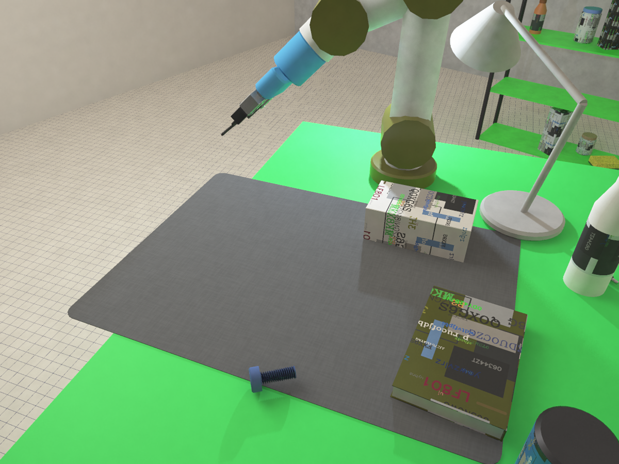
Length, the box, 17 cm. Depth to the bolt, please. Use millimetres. 595
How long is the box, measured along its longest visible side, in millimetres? 170
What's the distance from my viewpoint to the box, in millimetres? 782
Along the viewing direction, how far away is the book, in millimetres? 610
